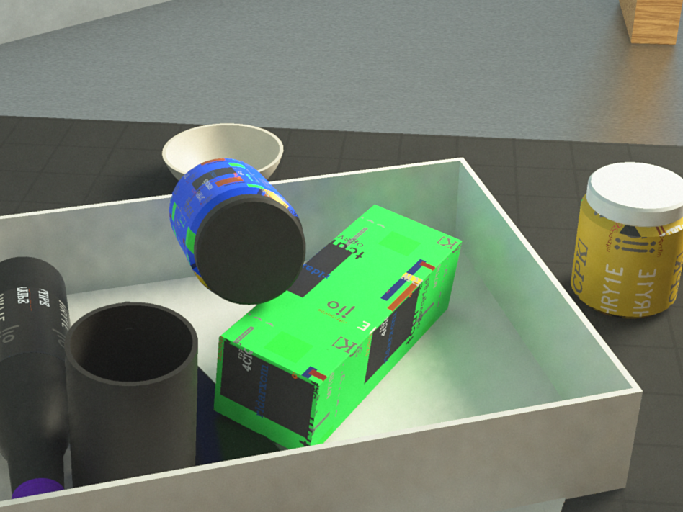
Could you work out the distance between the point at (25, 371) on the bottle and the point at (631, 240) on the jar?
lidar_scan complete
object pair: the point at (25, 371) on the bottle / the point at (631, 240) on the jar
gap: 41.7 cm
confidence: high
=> 41.7 cm
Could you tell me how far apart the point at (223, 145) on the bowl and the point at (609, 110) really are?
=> 213.4 cm
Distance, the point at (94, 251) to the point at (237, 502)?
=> 29.9 cm
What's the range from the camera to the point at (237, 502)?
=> 64 cm
